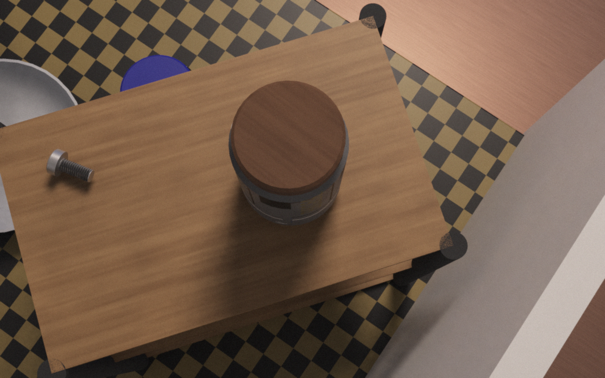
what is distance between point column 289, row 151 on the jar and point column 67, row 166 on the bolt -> ~197 mm
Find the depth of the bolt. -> ~582 mm
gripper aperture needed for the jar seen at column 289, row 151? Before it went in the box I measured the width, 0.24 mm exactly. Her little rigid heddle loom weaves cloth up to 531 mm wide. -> 0.24 mm can't be right. It looks like about 71 mm.
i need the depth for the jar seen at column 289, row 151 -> ~466 mm
